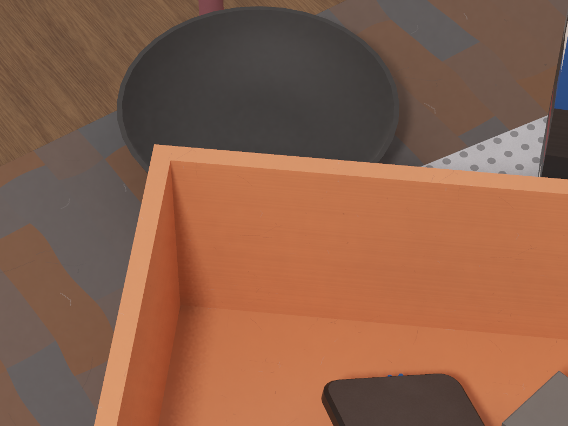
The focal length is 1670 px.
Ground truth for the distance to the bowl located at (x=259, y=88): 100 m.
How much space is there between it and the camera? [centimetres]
About 100.6 centimetres, going by the photo. Is 100 m a typo?
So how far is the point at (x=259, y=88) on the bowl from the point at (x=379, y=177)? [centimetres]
21.5 centimetres.
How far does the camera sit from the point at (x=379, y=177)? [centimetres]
80.7 centimetres.
